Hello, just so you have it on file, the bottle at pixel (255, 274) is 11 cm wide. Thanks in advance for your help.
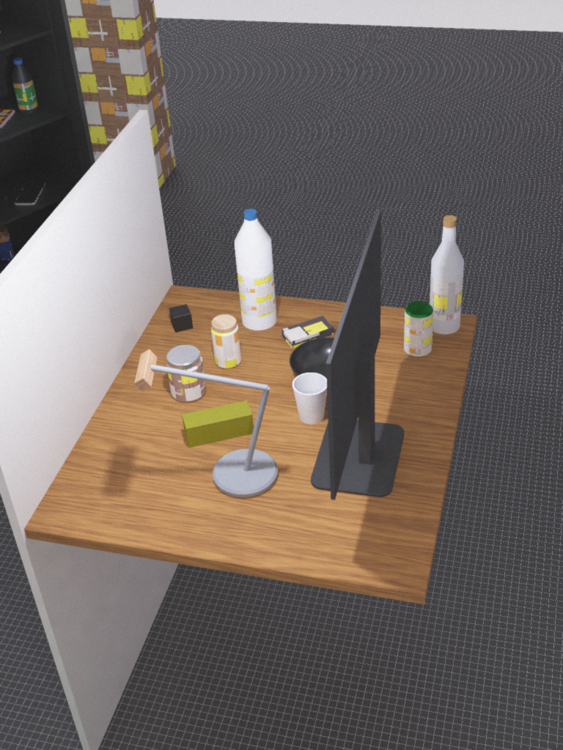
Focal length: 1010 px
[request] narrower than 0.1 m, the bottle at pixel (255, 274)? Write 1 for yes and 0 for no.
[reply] 0
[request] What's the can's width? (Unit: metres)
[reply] ~0.08 m
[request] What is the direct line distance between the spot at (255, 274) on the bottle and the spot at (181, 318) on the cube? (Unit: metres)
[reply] ~0.3 m
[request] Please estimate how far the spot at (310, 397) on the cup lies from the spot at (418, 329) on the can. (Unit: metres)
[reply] ~0.45 m
